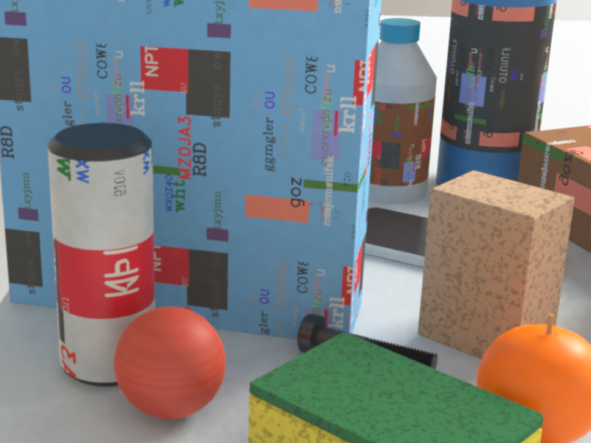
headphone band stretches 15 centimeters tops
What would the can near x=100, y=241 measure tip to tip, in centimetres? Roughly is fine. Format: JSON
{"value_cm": 14}

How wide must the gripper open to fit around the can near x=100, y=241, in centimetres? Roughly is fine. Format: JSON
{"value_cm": 5}

